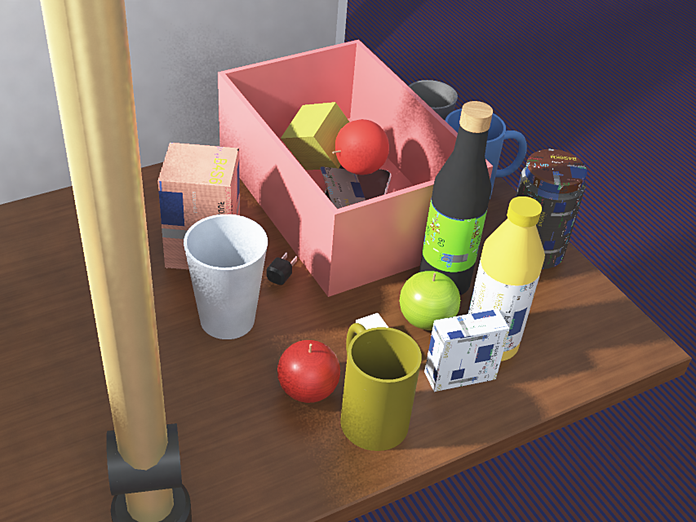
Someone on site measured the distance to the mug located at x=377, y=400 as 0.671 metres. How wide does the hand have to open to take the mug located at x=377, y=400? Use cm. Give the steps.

Distance from the camera = 67.1 cm (from the question)
Edges: (345, 384), (414, 394)
Size in pixels = sqrt((414 - 345)^2 + (394 - 384)^2) = 70 px
Focal length ≈ 940 px
True size = distance from the camera * size in pixels / focal length = 67.1 * 70 / 940 = 5.0 cm
